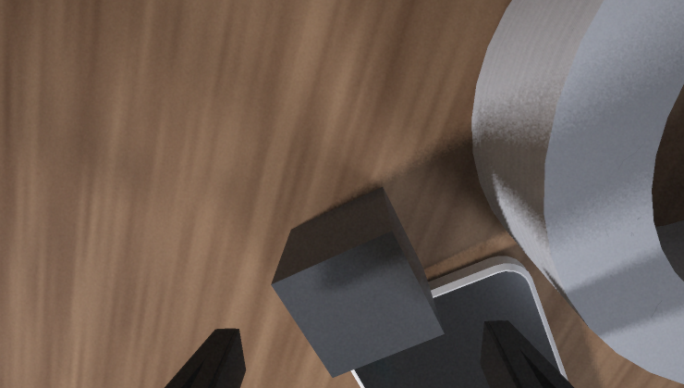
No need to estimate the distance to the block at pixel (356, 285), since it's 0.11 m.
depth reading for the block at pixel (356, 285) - 0.11 m
